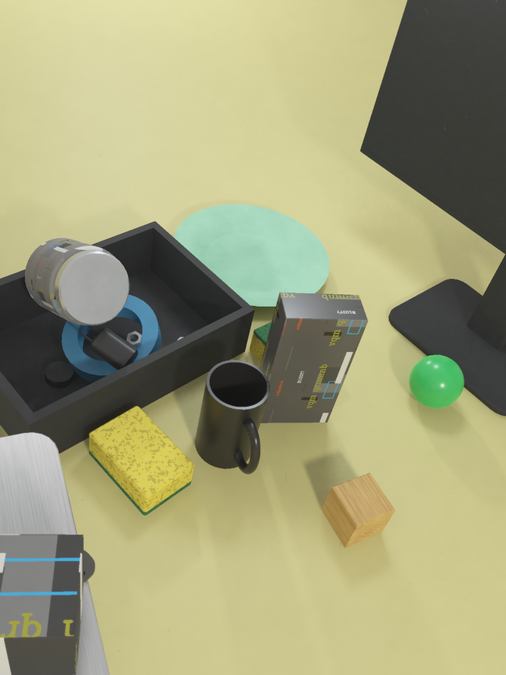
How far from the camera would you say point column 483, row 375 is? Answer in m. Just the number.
0.927
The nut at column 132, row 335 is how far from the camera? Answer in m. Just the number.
0.805
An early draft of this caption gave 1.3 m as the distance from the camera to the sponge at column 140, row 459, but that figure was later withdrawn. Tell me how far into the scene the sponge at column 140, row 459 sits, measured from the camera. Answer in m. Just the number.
0.715
